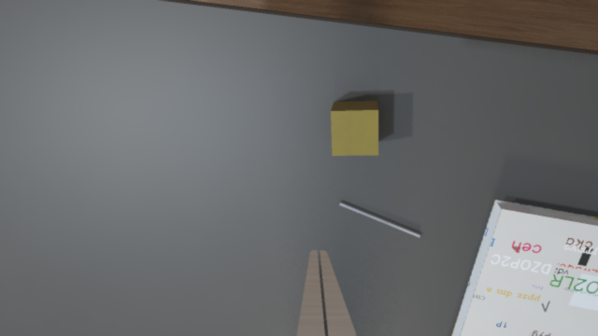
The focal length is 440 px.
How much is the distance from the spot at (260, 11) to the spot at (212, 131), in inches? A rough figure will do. 4
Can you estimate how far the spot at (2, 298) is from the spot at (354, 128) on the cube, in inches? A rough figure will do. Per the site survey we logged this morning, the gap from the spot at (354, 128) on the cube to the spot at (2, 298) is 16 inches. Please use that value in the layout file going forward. 16
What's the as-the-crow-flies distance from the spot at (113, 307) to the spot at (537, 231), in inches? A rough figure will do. 15
